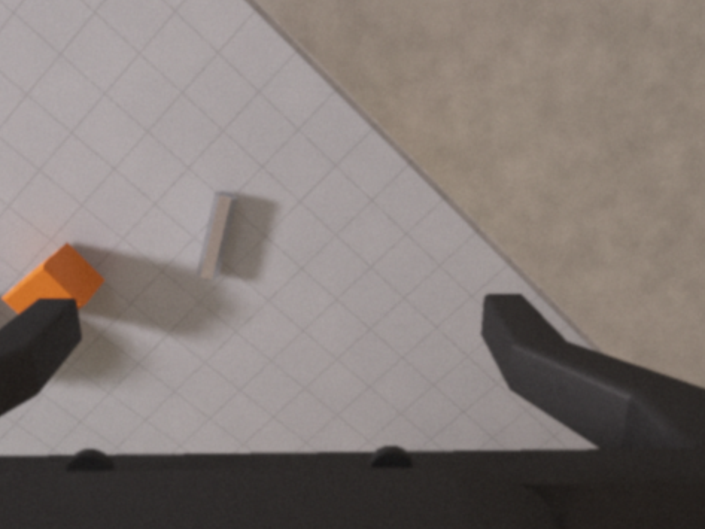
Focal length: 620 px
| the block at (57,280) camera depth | 21.2 cm |
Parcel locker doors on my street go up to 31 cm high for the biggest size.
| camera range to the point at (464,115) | 109 cm |
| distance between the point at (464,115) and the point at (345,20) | 26.5 cm |
